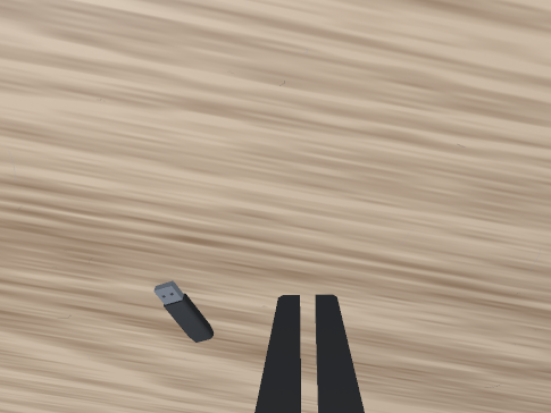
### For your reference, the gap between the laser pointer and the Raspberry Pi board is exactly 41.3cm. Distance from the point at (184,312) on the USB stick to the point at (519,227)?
19cm.

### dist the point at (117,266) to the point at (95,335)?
6.6cm.

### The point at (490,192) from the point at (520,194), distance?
1.5cm.

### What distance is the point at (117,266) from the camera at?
33.6cm.

